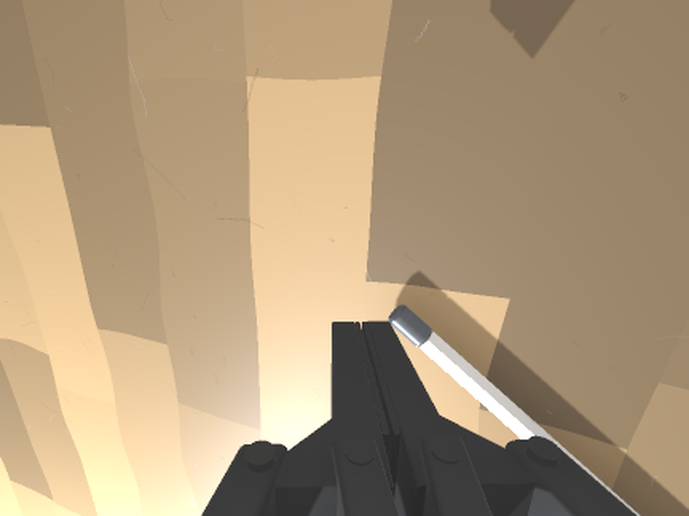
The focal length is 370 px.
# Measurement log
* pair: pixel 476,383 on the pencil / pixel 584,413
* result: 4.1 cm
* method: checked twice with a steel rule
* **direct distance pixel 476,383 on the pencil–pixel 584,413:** 4.1 cm
